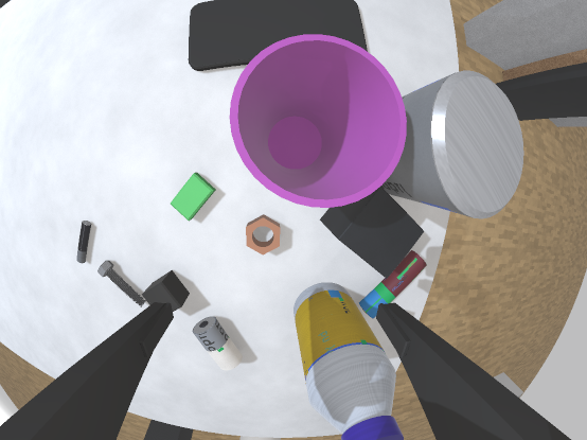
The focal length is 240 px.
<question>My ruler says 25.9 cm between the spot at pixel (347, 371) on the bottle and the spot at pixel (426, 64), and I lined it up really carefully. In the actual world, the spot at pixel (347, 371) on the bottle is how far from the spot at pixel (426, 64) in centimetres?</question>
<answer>25.9cm</answer>
